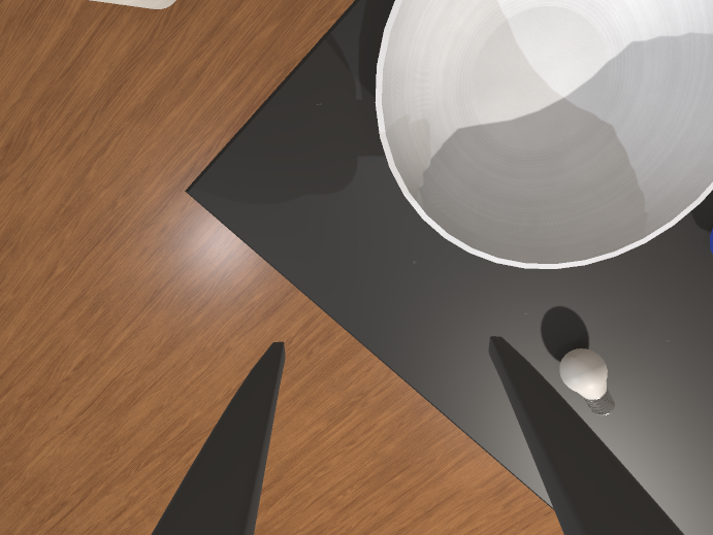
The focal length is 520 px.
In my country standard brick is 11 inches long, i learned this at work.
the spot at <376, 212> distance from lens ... 13 inches.
